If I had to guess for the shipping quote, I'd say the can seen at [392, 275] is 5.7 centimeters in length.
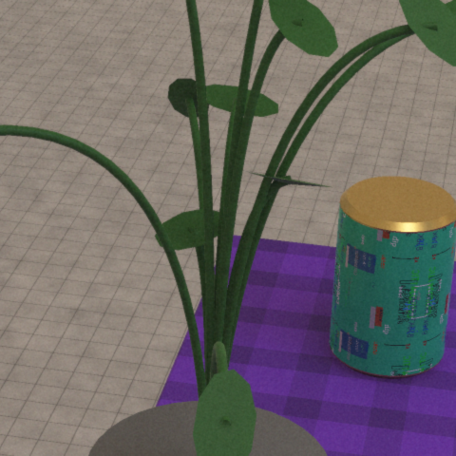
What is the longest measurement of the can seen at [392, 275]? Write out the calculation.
Depth ≈ 99.3 cm
Opposite edges: (382, 377), (402, 176)
Apparent size = √((402 − 382)² + (377 − 176)²) = 202 px
Focal length ≈ 1580 px
True size = depth × apparent size / focal length = 99.3 × 202 / 1580 = 12.7 cm
